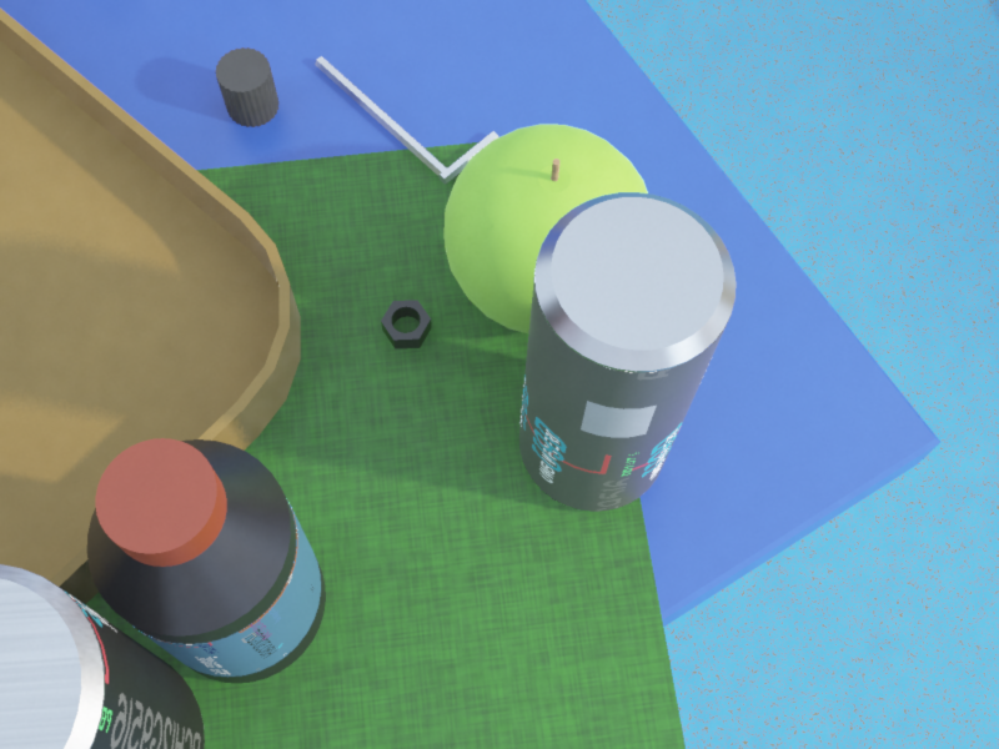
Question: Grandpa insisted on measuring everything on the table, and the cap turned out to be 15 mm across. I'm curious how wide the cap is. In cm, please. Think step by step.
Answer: Real size = 1.5 cm, as given
No estimate is needed, so the answer is 1.5 cm.
